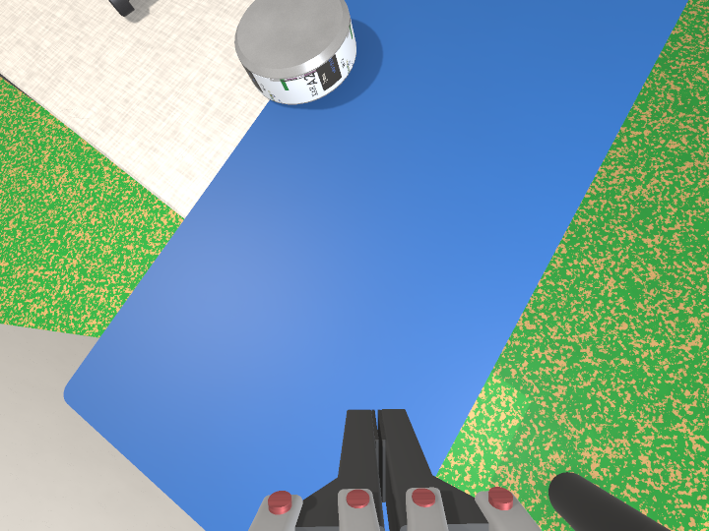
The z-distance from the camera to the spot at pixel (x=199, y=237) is 281 millimetres.
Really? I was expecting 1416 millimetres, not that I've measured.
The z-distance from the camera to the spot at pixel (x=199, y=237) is 281 millimetres.
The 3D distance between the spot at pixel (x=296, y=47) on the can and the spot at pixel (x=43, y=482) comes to 565 millimetres.
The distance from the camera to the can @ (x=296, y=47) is 269 millimetres.
